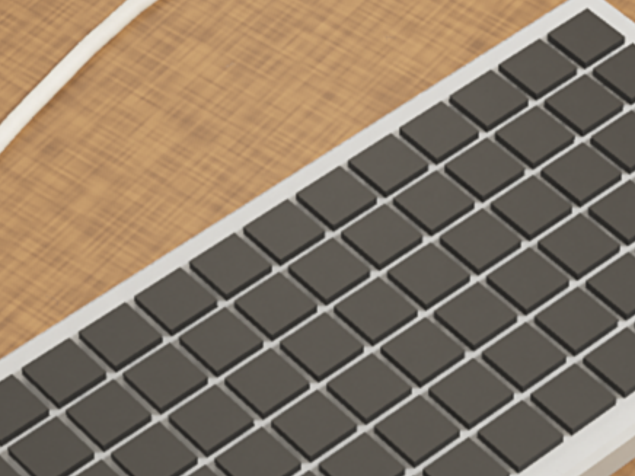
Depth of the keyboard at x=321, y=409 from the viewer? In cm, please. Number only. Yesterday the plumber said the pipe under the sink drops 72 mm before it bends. 87.9
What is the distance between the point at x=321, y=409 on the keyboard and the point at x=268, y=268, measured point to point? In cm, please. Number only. 5.2
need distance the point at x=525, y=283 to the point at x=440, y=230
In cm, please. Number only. 3.1
